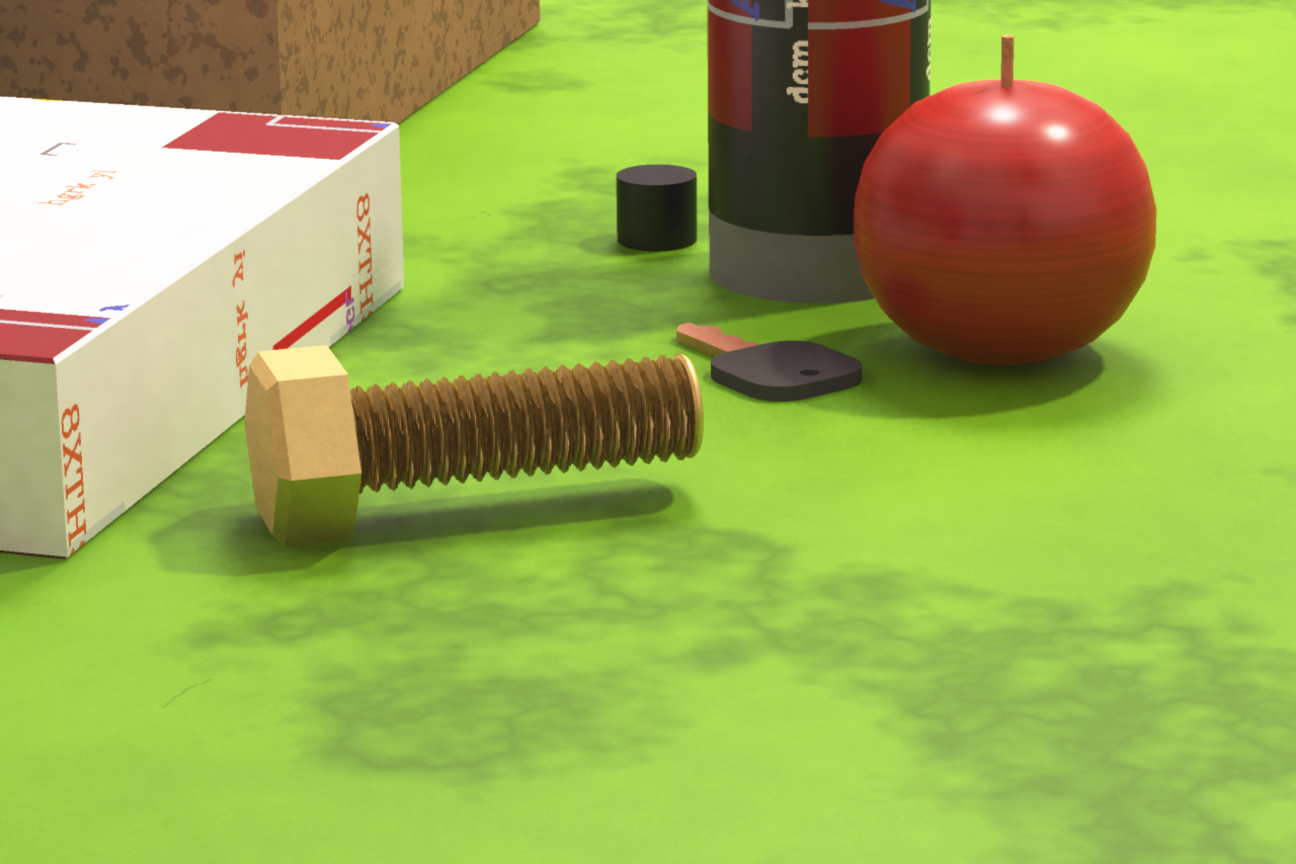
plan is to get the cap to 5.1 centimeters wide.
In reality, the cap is 1.8 centimeters wide.
